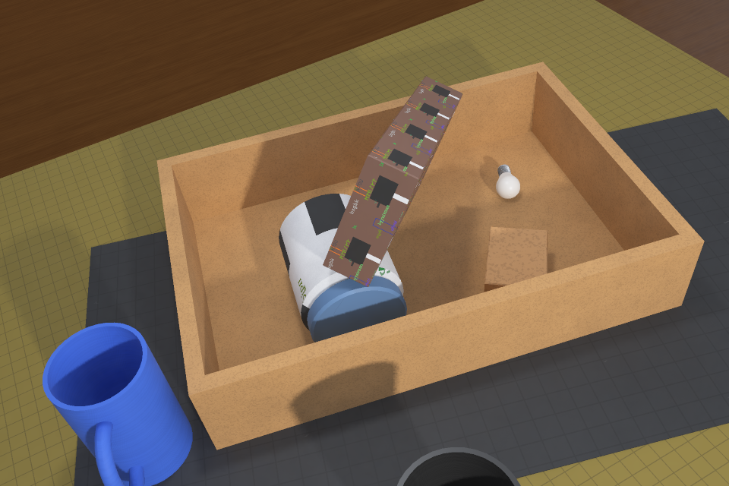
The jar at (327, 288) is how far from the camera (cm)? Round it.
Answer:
52
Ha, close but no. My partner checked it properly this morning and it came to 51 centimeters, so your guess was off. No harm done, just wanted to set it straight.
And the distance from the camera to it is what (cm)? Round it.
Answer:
51
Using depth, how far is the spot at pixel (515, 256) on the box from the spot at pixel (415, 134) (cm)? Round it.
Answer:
14
